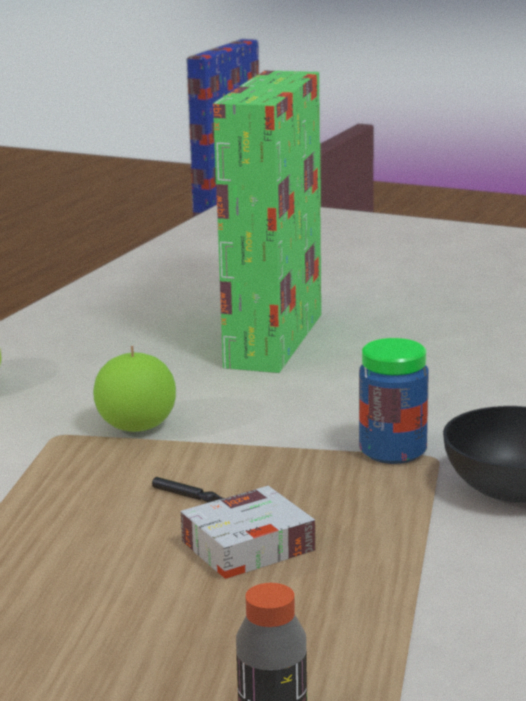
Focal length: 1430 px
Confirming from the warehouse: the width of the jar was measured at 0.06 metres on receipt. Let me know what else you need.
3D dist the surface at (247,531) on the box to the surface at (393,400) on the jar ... 0.212 metres
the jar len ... 0.112 metres
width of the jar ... 0.06 metres
